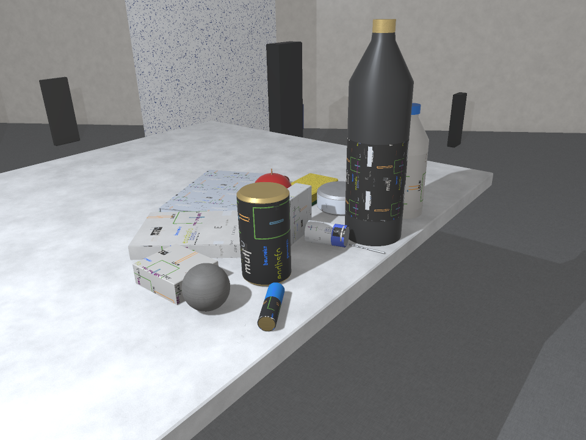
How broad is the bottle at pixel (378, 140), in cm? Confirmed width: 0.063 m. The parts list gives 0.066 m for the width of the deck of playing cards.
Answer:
6.3
